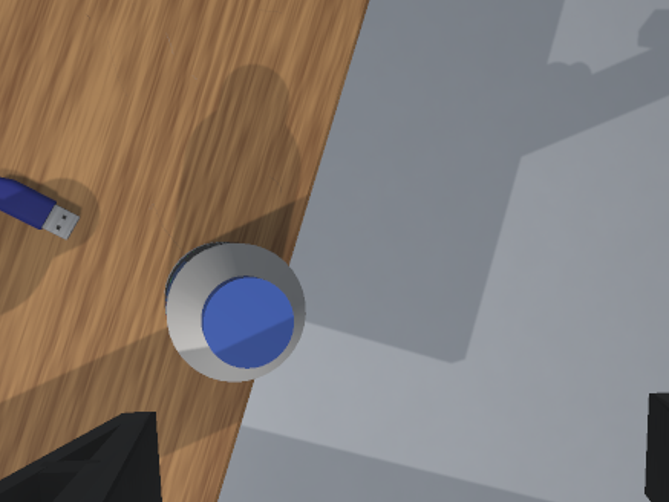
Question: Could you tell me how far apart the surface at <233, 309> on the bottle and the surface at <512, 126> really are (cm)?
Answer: Just about 110.9 centimetres.

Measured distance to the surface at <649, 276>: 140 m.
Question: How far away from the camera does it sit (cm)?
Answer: Roughly 135.1 centimetres. The 140 m figure must have the wrong number or unit.

